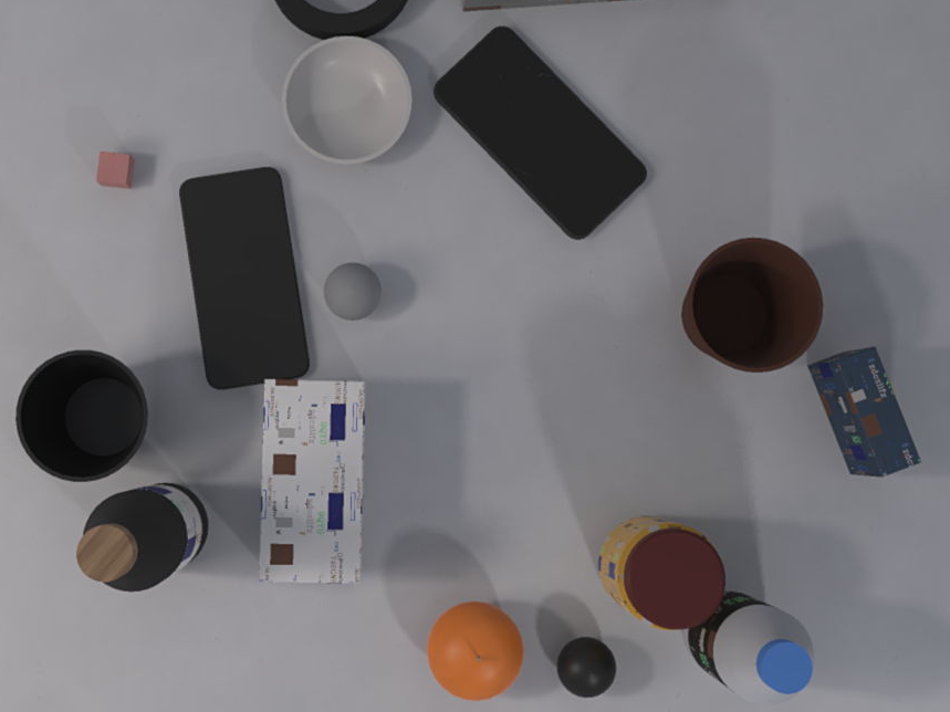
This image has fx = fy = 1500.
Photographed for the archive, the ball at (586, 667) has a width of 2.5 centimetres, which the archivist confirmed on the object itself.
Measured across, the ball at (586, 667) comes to 2.5 centimetres.
